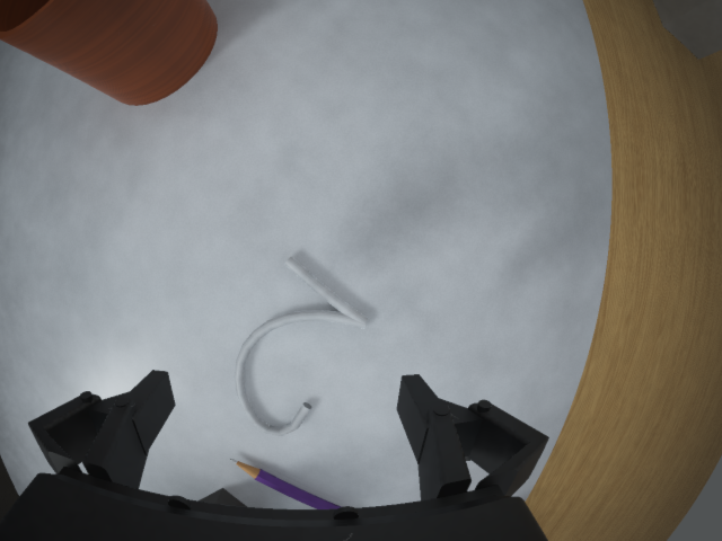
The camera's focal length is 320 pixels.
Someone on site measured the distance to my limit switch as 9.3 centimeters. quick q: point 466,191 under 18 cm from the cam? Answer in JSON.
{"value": true}

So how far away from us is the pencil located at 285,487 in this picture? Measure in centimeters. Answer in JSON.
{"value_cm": 16.2}

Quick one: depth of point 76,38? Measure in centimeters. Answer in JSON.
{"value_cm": 6.2}

